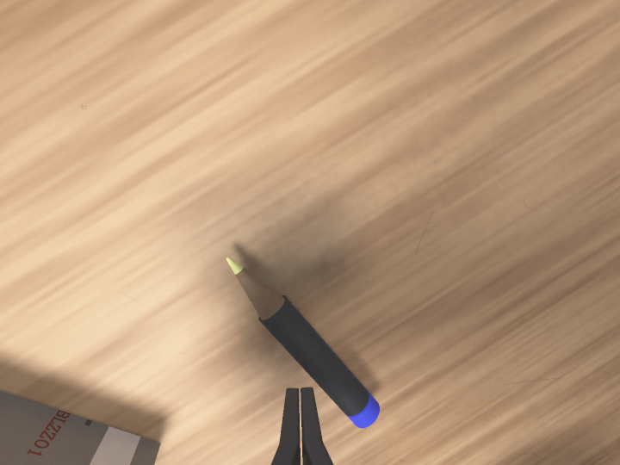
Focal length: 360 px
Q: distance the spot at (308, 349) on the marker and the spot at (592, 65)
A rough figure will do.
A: 0.17 m
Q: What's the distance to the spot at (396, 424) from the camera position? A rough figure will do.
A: 0.17 m
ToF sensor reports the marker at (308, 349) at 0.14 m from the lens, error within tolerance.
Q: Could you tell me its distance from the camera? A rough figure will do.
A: 0.14 m
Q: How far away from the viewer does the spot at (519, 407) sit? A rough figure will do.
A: 0.18 m
